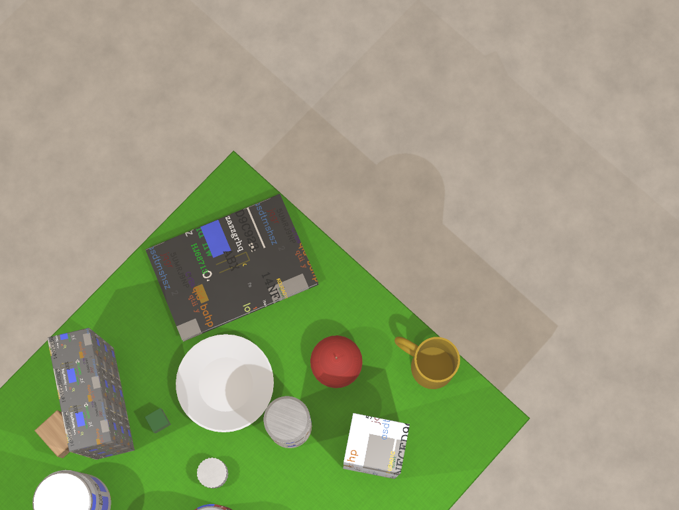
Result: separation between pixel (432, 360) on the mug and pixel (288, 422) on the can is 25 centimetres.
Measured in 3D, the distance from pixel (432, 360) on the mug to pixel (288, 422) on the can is 25 centimetres.
